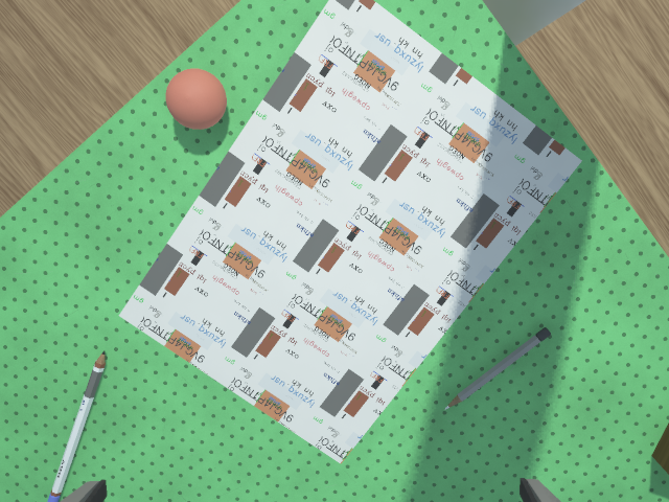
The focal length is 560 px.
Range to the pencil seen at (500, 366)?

The z-distance from the camera to the pencil seen at (500, 366) is 42 cm.

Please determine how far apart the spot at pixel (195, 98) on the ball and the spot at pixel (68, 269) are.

As the crow flies, the spot at pixel (195, 98) on the ball to the spot at pixel (68, 269) is 17.2 cm.

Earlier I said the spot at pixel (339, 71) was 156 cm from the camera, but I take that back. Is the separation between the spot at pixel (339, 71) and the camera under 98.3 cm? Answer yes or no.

Yes

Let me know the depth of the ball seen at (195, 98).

Relative to the camera, the ball seen at (195, 98) sits at a depth of 36.3 cm.

